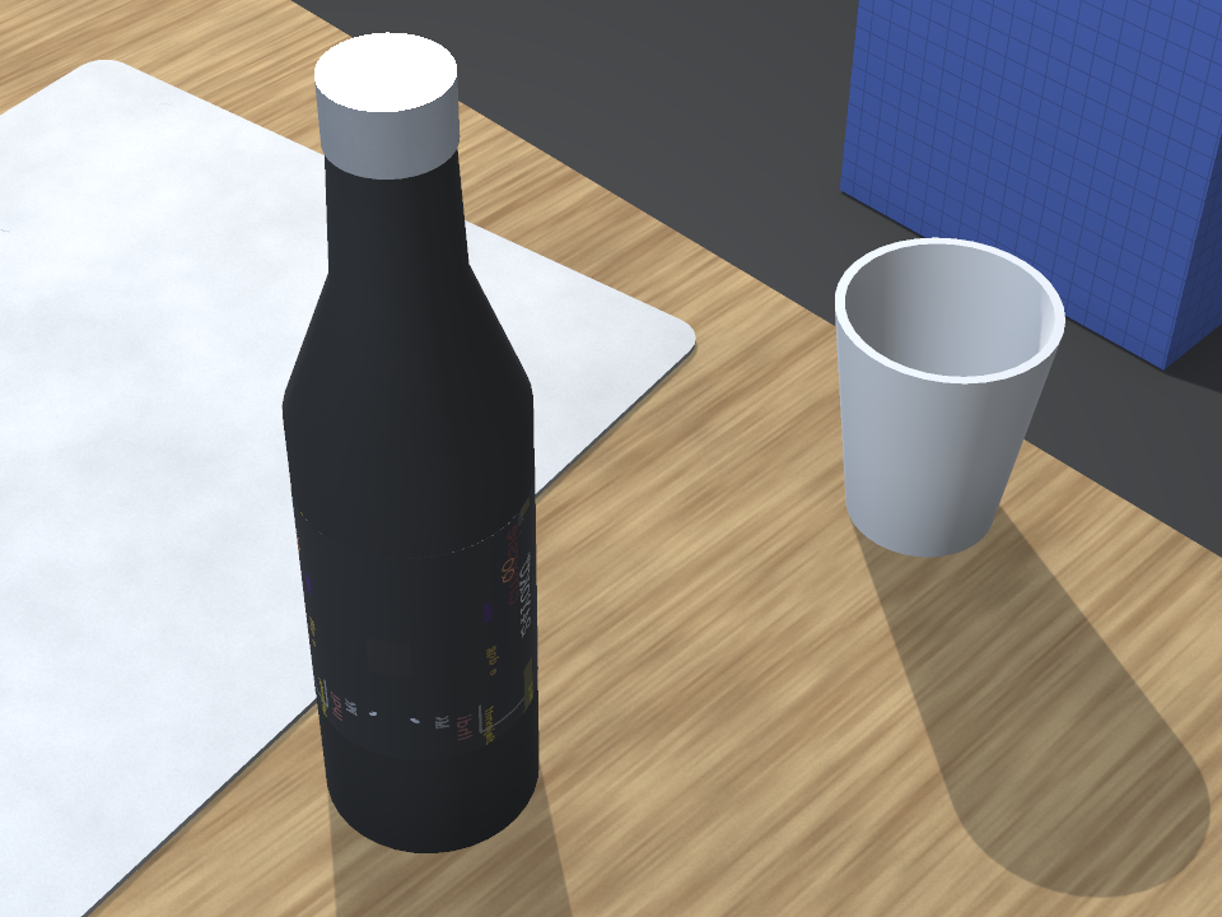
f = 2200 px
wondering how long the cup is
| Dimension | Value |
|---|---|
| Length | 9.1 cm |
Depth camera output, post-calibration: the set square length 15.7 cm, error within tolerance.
9.1 cm end to end.
